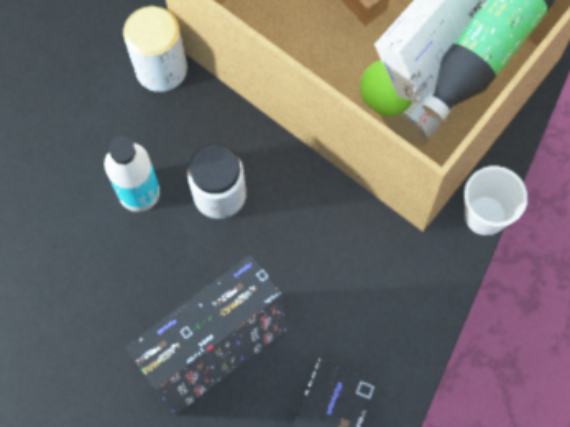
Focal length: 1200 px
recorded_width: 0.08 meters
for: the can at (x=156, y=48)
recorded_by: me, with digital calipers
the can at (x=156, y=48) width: 0.08 meters
